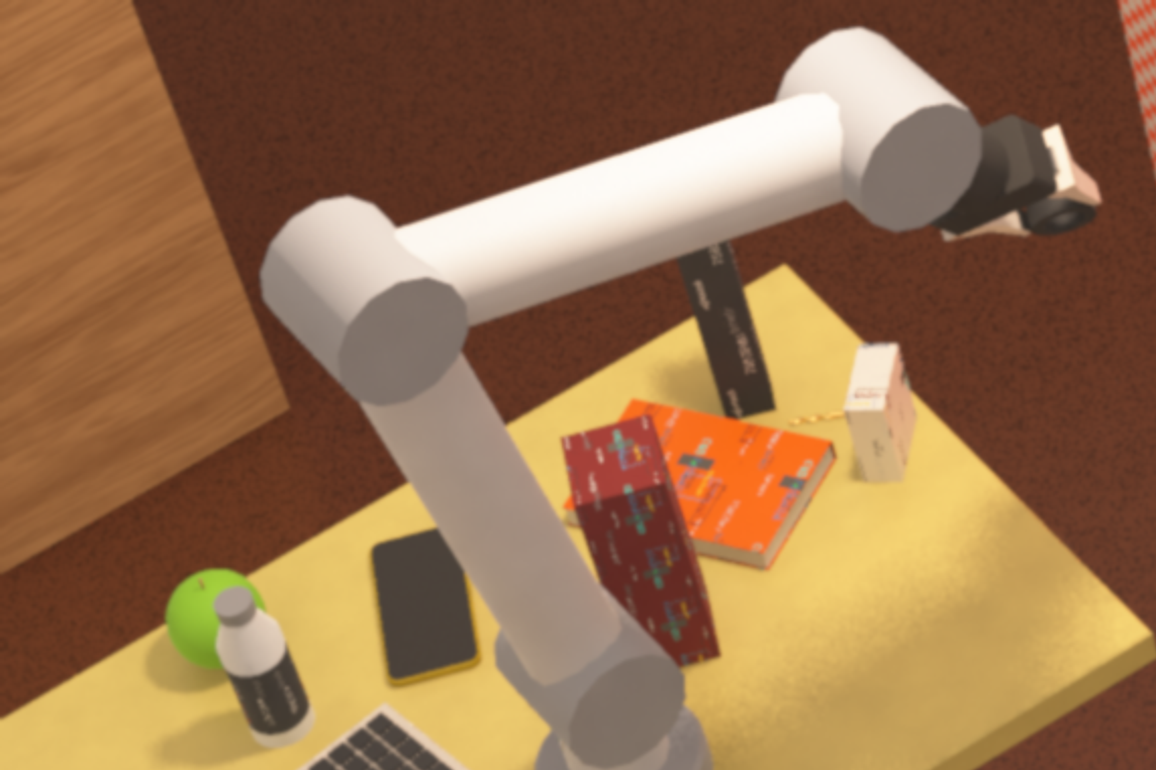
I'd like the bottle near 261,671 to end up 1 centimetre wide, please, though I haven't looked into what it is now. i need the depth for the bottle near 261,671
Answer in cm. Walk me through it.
Actual span ≈ 5.0 cm
Edge pixels: (229, 679), (290, 653)
Span in the image = √((290 − 229)² + (679 − 653)²) = 66 px
Focal length ≈ 5310 px
Depth = focal length × actual span / span in the image = 5310 × 5.0 / 66 = 402.3 cm
